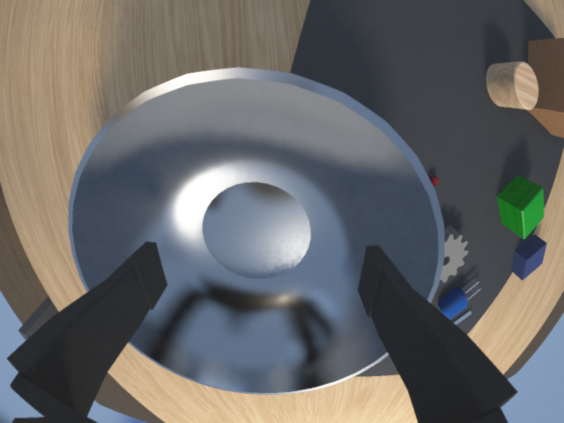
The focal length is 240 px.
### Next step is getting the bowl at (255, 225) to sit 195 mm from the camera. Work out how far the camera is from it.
141 mm

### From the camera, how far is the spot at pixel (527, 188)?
112 mm

